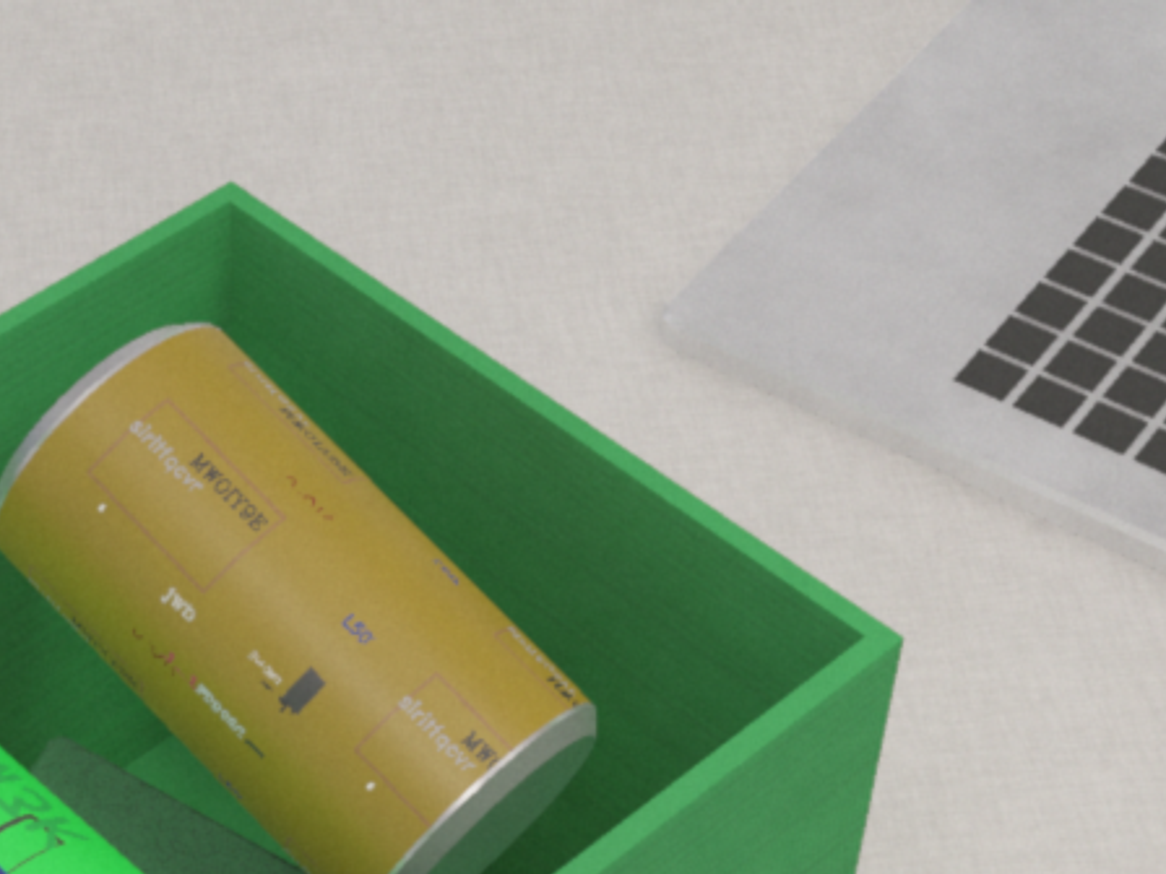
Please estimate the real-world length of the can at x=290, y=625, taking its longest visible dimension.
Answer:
Roughly 0.13 metres.
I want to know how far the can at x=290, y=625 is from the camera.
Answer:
It's about 0.629 metres away.
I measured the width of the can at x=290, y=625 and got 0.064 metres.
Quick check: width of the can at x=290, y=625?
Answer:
I'll go with the given 0.064 metres.
